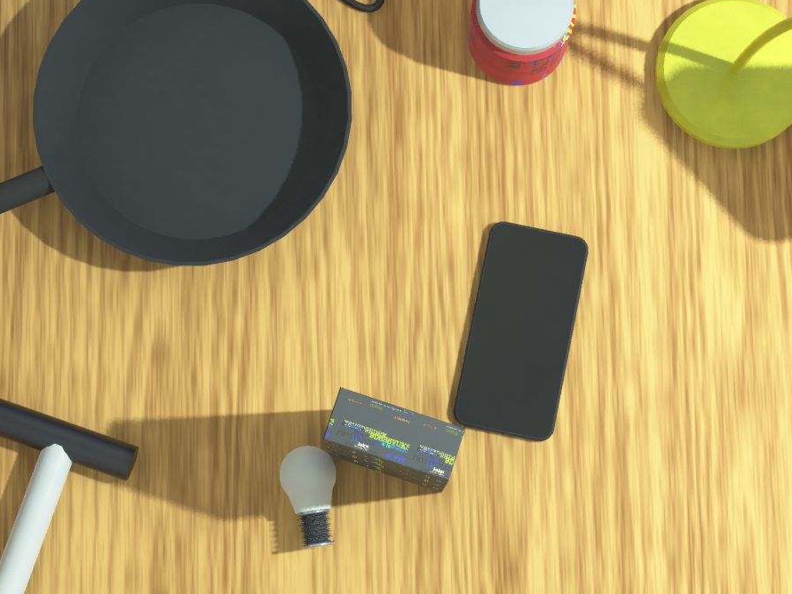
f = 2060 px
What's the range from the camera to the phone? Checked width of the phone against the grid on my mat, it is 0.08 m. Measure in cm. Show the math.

True span = 8.0 cm (your figure)
Edge pixels: (472, 321), (570, 341)
Span in pixels = sqrt((570 - 472)^2 + (341 - 321)^2) = 100 px
Depth = focal length * true span / span in pixels = 2060 * 8.0 / 100 = 164.8 cm
